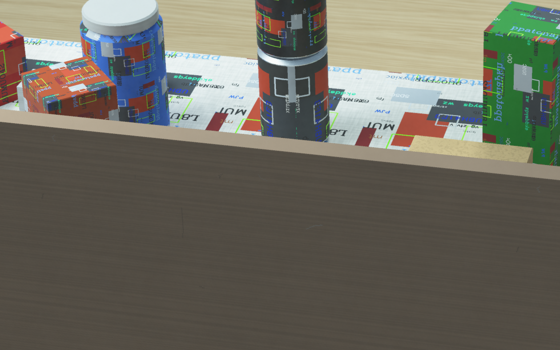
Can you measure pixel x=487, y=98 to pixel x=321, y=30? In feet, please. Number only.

0.6

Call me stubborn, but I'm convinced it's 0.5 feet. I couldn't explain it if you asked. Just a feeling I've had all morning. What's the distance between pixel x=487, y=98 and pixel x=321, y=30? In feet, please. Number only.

0.6

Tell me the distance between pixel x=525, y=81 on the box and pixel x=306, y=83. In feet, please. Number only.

0.8

